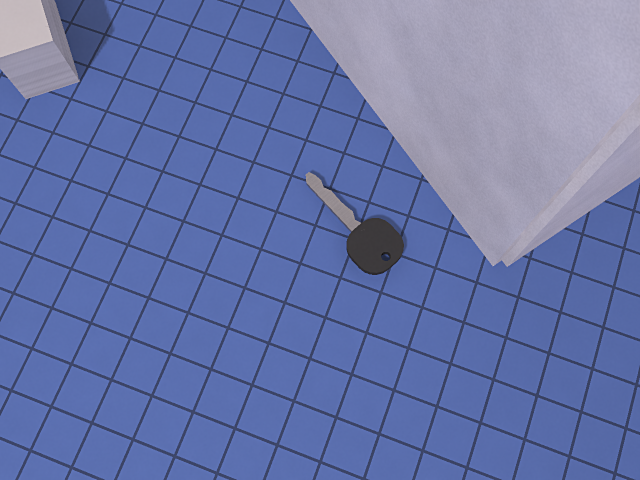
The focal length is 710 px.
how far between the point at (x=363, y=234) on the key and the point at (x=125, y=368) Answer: about 0.111 m
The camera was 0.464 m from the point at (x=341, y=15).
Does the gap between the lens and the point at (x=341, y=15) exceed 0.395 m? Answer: yes
